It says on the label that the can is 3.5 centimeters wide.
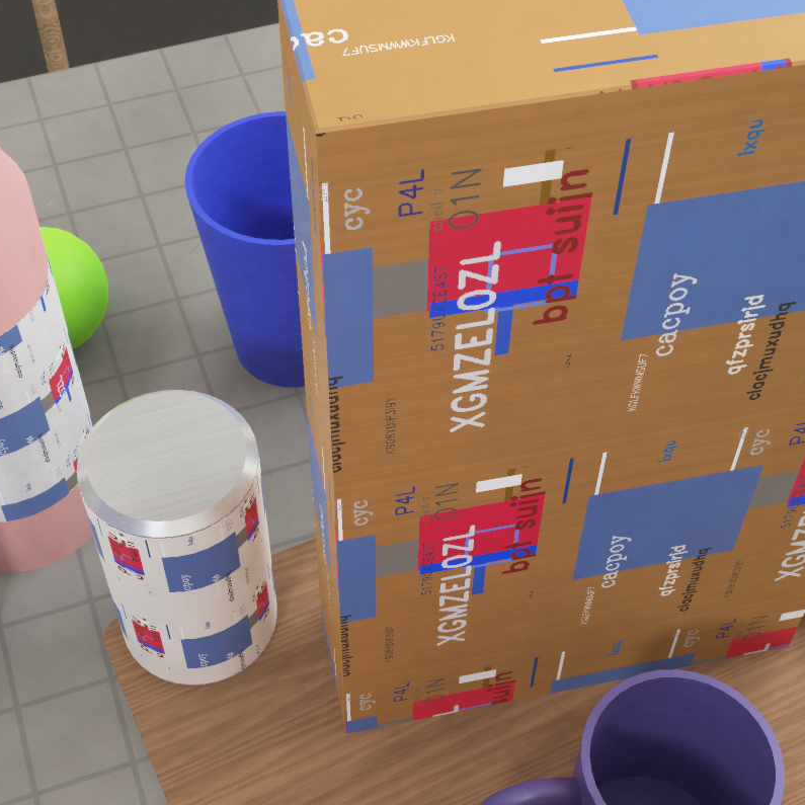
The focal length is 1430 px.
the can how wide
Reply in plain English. 3.5 centimeters
